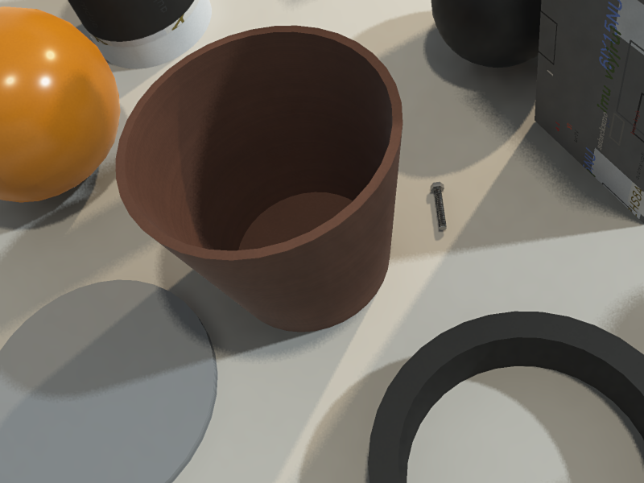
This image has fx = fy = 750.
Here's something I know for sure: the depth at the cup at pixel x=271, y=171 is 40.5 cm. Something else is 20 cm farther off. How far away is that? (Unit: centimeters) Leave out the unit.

60.5

